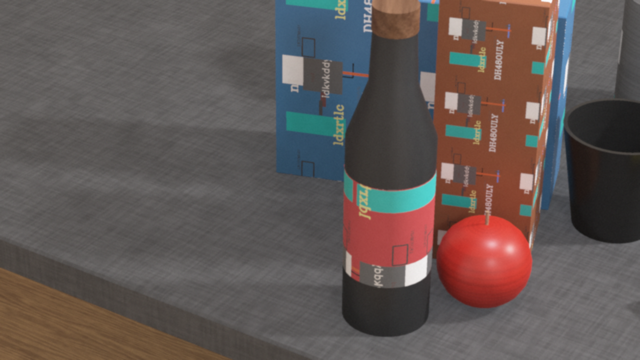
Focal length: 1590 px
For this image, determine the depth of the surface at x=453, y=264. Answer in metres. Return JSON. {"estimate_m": 1.075}
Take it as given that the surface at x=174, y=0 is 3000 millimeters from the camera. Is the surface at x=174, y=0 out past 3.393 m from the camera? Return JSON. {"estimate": false}
